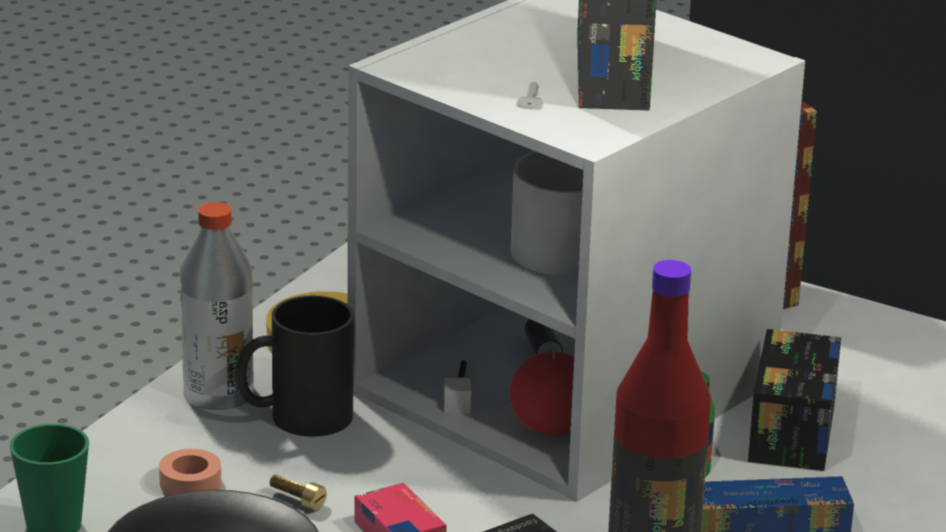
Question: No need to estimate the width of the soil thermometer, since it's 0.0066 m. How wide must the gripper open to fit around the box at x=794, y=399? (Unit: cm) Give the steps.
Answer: Depth ≈ 248.8 cm
Endpoints: (753, 395), (834, 404)
Size in the image = √((834 − 753)² + (404 − 395)²) = 81 px
Focal length ≈ 2820 px
True size = depth × size in the image ÷ focal length = 248.8 × 81 ÷ 2820 = 7.1 cm
